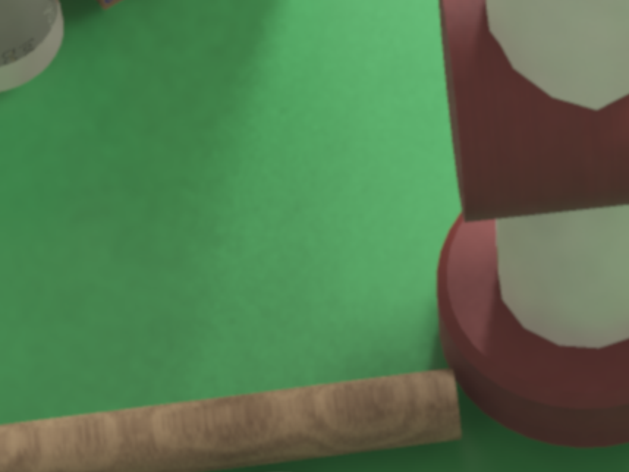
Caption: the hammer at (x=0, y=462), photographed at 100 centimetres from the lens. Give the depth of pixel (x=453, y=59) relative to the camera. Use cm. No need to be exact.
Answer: Depth: 90 centimetres.
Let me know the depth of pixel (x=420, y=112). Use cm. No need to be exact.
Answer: 109 centimetres from the camera.
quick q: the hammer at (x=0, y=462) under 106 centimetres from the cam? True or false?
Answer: true
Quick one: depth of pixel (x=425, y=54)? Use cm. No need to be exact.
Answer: Depth: 110 centimetres.
